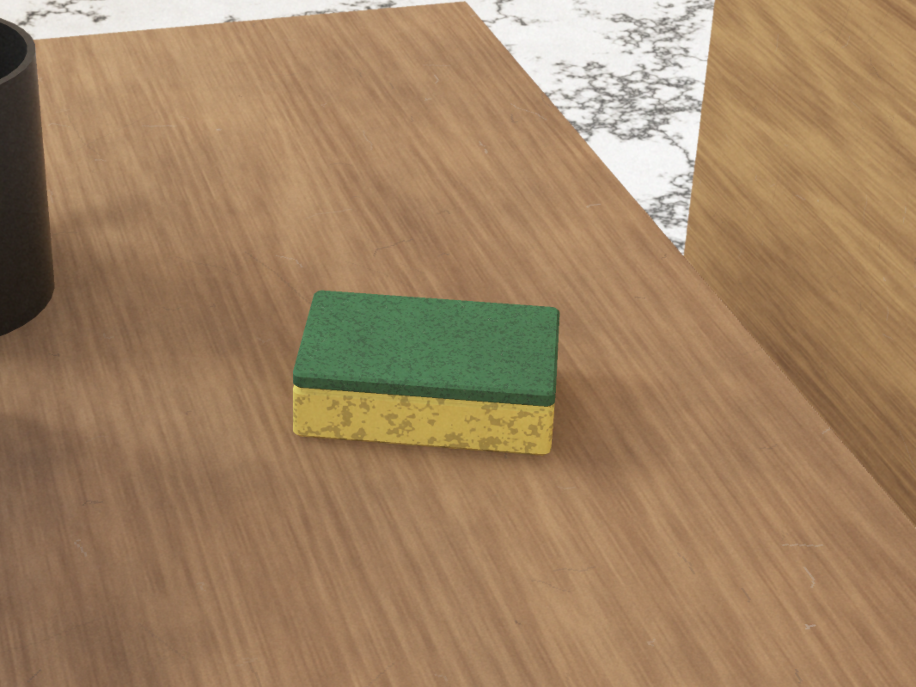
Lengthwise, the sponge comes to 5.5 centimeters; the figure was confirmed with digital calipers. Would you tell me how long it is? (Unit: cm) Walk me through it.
Actual size = 5.5 cm (given)
Answer: 5.5 cm
